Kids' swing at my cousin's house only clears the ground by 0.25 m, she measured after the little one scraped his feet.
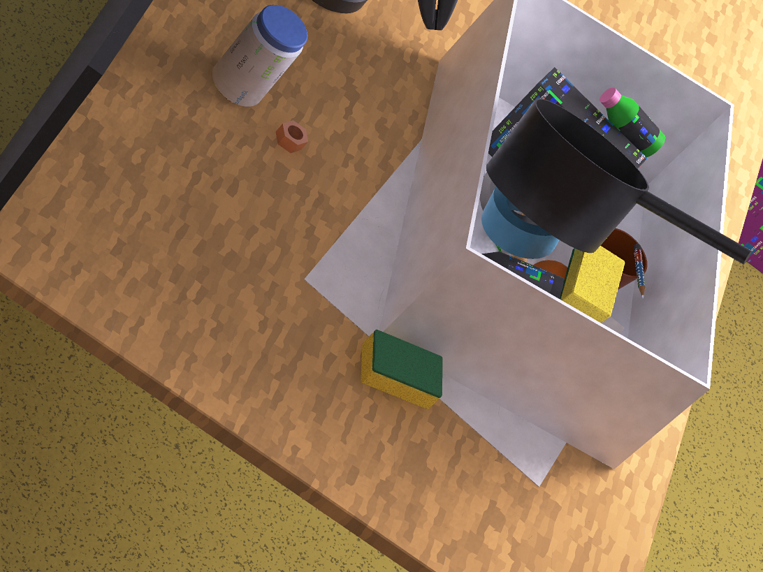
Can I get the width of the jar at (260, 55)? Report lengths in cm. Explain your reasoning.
Depth ≈ 332.4 cm
Opposite edges: (237, 37), (282, 73)
Size in the image = √((282 - 237)² + (73 - 37)²) = 58 px
Focal length ≈ 2400 px
Actual size = depth × size in the image / focal length = 332.4 × 58 / 2400 = 8.0 cm
